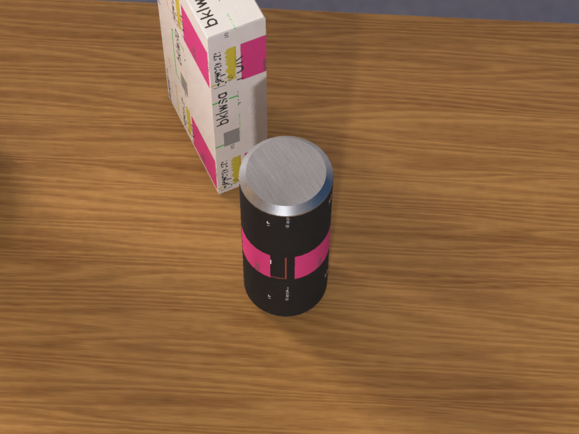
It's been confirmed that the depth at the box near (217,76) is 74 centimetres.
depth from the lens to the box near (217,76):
74 centimetres
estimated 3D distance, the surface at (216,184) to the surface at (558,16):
41.1 centimetres
